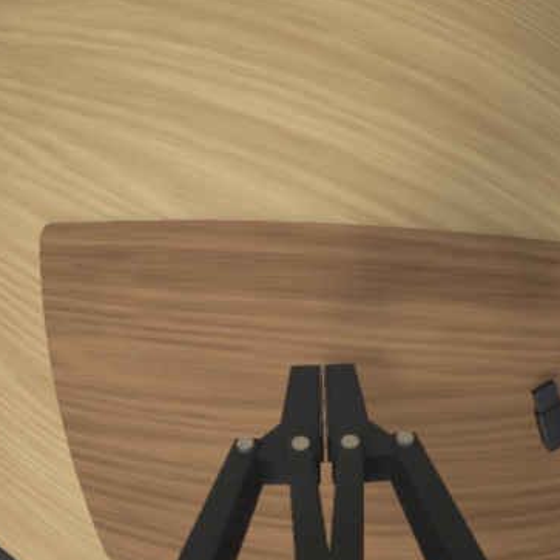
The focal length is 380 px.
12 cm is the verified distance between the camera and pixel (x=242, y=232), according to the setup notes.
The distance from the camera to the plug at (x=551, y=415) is 10 cm.
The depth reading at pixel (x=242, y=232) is 12 cm.
